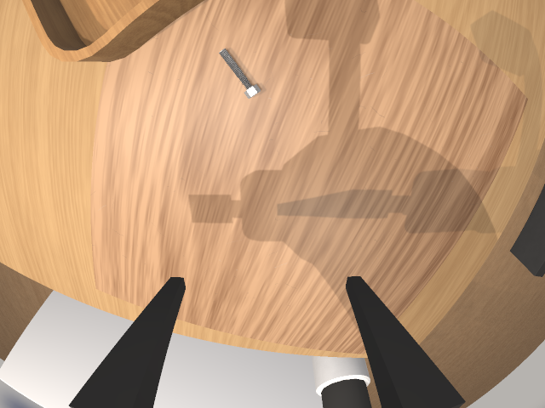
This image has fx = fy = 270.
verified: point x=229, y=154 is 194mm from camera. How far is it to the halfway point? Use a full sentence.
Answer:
Going by the figure you gave, it's 97mm.
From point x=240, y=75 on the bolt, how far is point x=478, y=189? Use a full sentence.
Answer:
Going straight from point x=240, y=75 on the bolt to point x=478, y=189 covers 239mm.
